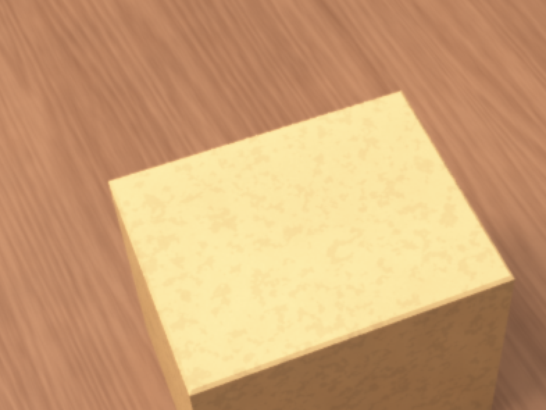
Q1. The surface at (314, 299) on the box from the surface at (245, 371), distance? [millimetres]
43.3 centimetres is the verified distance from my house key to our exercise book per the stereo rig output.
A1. 23mm or so.

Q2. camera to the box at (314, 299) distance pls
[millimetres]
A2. The depth is 261mm.

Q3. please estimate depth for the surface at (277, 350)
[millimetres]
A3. It's about 254mm away.

